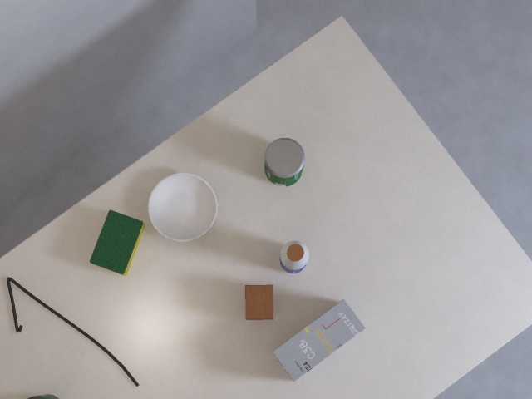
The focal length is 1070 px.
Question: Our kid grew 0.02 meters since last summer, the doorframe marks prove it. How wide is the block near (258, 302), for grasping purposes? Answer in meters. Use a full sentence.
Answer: The block near (258, 302) has a width of 0.05 meters.

